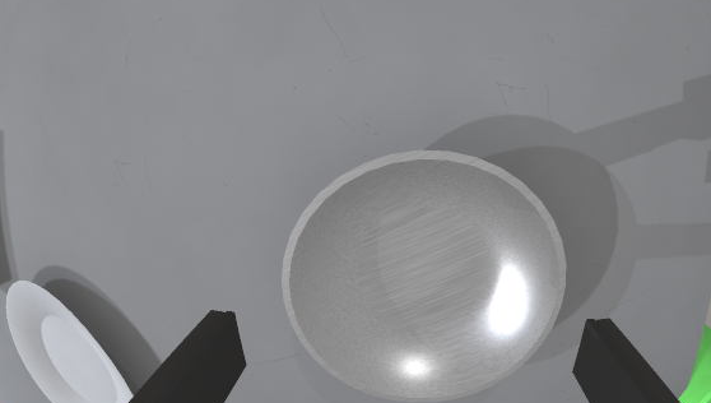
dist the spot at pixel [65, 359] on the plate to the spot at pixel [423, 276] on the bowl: 0.275 m.
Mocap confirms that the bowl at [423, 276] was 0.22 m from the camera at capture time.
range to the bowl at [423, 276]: 0.22 m.
